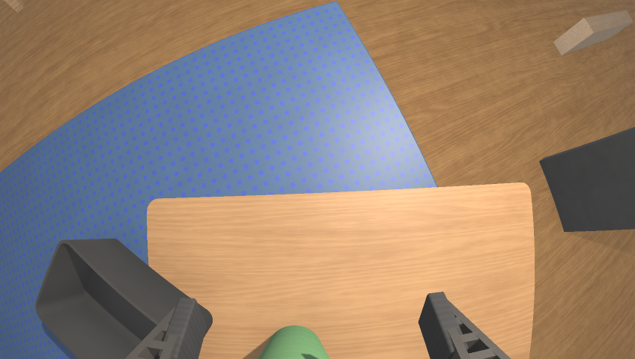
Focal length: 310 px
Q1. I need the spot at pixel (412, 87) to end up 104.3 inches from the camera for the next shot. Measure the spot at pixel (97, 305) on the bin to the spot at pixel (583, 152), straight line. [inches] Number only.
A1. 60.7

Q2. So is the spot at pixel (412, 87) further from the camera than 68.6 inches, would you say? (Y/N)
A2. N.

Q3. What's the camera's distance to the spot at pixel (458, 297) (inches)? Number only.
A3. 10.1

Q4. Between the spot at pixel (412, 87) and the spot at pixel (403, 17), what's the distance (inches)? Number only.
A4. 15.5

